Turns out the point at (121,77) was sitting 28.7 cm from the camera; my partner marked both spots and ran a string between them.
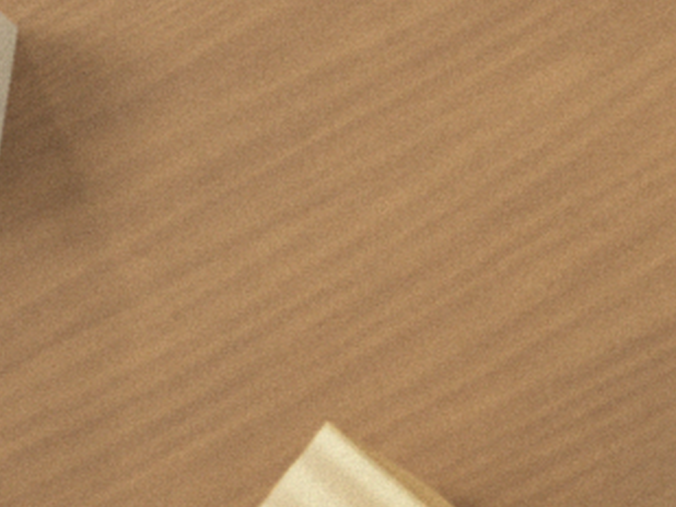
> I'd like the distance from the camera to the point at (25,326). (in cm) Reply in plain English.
26.9 cm from the camera.
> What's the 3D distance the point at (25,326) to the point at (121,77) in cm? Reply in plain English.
I get 5.9 cm.
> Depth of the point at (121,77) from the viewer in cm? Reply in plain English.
28.7 cm from the camera.
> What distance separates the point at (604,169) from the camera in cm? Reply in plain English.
It's 22.7 cm away.
